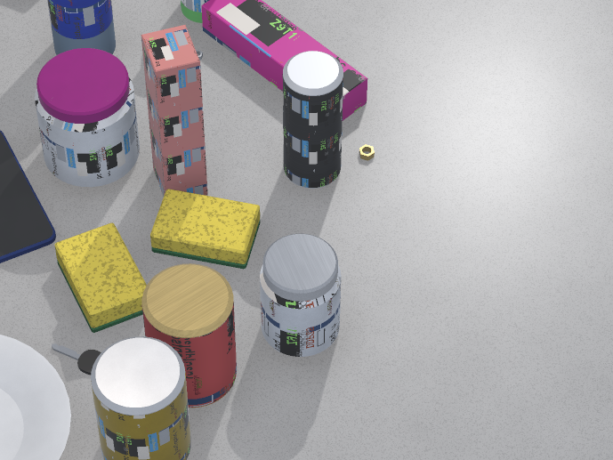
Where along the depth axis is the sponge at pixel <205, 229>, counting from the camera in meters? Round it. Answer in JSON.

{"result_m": 1.7}

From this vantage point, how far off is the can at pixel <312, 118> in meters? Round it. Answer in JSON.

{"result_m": 1.7}

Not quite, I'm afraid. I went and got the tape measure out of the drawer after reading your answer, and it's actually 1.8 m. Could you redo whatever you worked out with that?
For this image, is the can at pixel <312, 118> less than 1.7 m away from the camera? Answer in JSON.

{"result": false}

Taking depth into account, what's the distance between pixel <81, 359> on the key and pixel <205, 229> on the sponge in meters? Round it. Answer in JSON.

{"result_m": 0.2}

